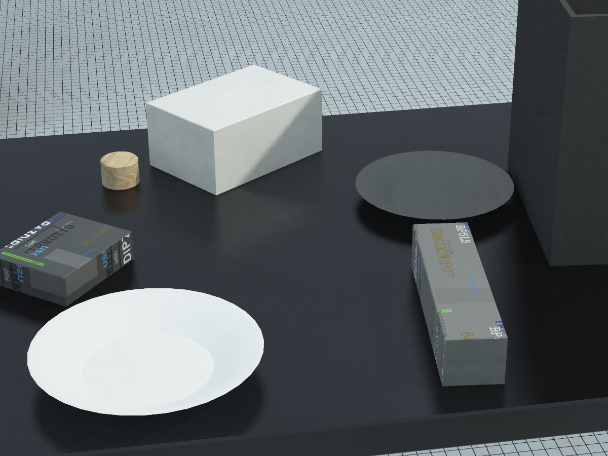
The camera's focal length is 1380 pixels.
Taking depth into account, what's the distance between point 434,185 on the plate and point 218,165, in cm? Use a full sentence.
The Euclidean distance from point 434,185 on the plate to point 218,165 measures 20 centimetres.
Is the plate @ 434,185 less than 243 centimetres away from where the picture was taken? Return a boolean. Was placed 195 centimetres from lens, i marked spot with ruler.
true
